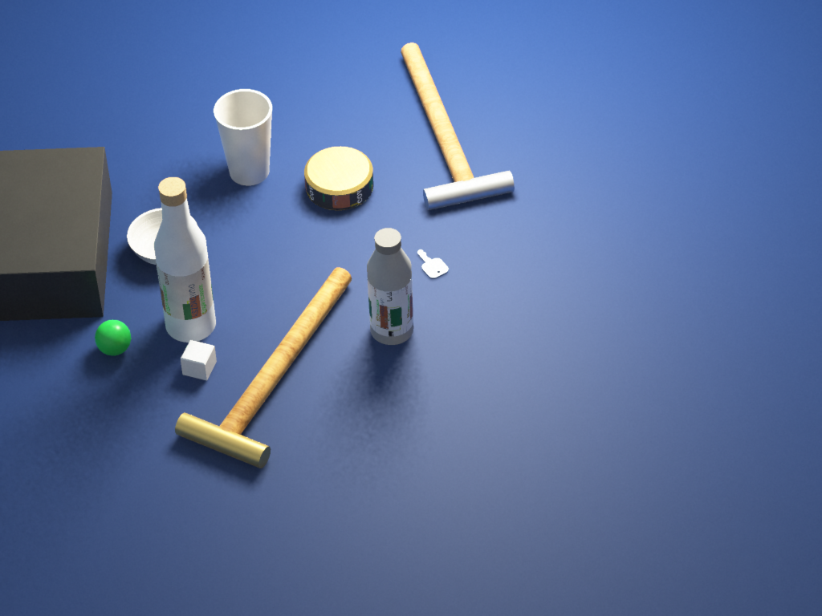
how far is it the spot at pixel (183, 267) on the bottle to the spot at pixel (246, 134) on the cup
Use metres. 0.26 m.
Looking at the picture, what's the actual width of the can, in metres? 0.08 m.
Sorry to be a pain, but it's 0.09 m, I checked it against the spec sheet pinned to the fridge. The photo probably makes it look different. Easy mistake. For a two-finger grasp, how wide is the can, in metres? 0.09 m.
